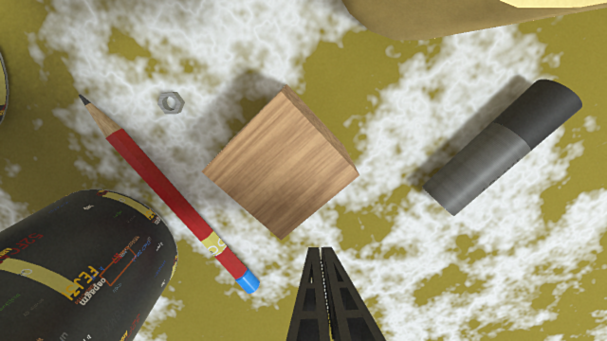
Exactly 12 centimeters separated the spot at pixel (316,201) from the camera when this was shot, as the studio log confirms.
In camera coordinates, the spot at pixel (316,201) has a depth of 12 centimeters.
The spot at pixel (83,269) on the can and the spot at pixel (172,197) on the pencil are 5.3 centimeters apart.
